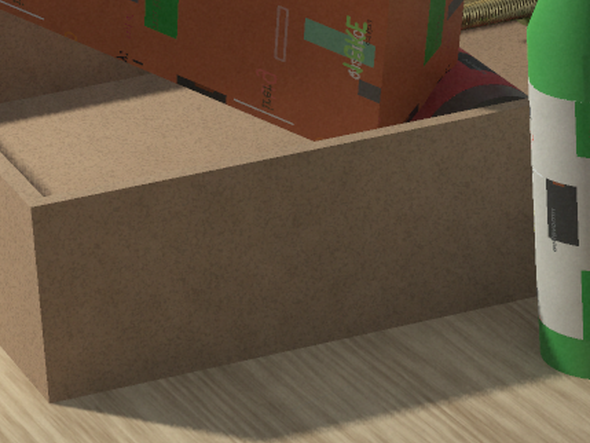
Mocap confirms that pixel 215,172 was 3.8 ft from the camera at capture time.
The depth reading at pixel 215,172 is 3.8 ft.
